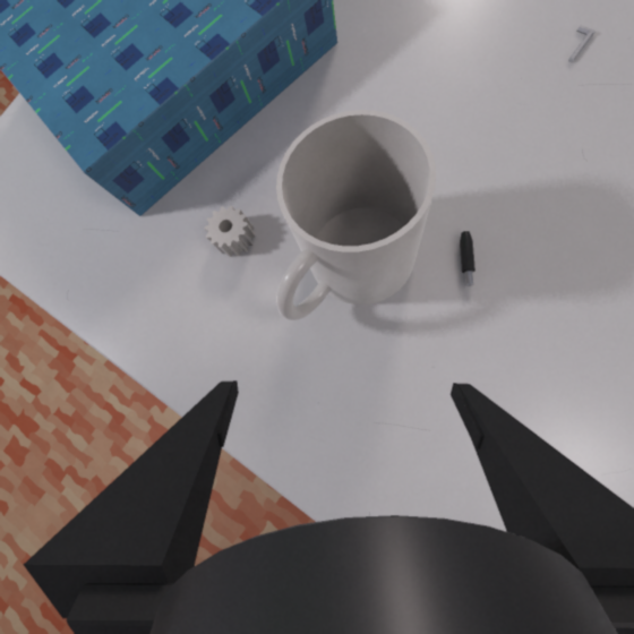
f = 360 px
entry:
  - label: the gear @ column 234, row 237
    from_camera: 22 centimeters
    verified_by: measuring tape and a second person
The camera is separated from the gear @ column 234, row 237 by 22 centimeters.
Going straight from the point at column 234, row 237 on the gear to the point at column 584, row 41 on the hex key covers 25.1 centimeters.
